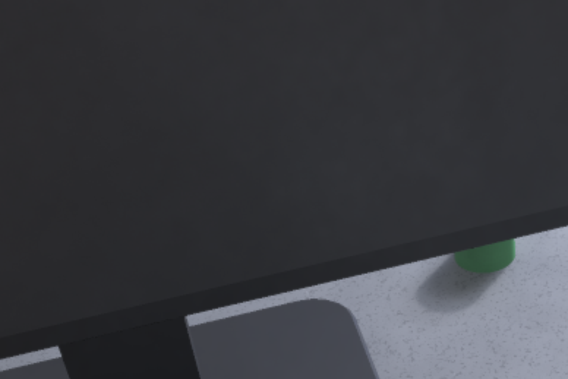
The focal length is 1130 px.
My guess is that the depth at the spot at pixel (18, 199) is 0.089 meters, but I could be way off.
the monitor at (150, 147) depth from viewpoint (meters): 0.44
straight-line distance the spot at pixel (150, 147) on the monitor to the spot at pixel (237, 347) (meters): 0.165
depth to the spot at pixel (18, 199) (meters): 0.442
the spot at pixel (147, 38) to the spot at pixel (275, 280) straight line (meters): 0.121
